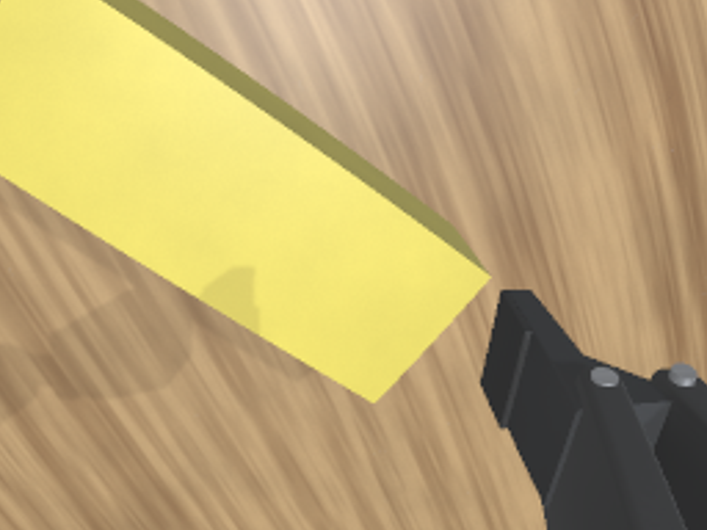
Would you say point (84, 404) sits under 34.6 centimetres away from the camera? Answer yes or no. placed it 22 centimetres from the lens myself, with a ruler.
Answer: Yes
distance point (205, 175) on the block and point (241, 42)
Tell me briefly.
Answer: Straight line: 3.9 centimetres.
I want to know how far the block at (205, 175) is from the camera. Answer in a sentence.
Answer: The camera is 16.4 centimetres from the block at (205, 175).
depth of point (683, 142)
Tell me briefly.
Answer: 22 centimetres from the camera.
